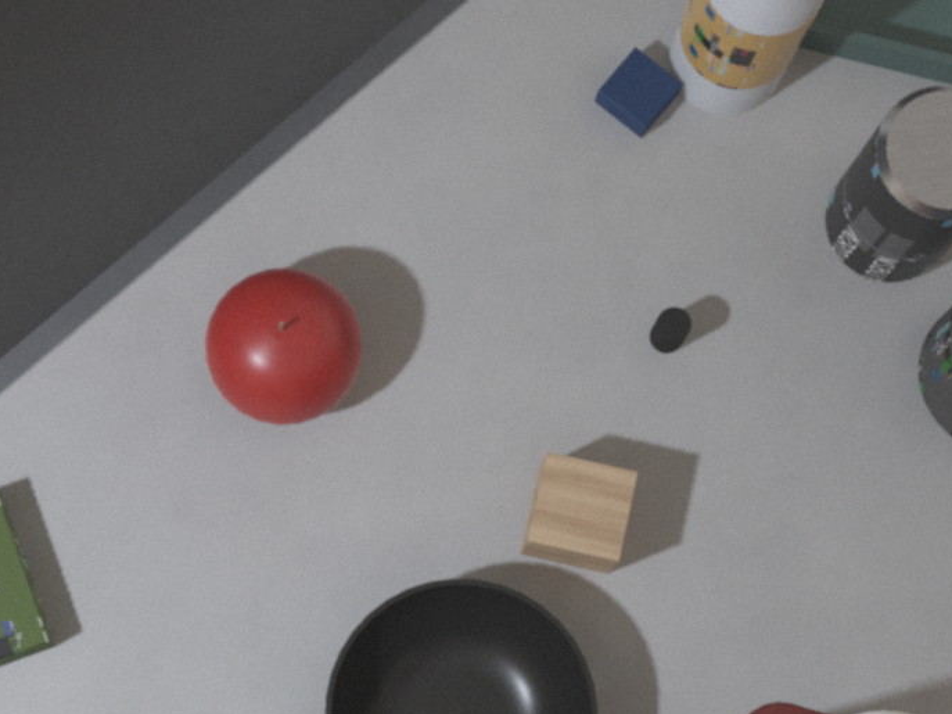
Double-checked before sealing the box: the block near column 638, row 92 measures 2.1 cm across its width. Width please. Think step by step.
True span = 2.1 cm (from the question)
There's nothing to calculate: the width is 2.1 cm.
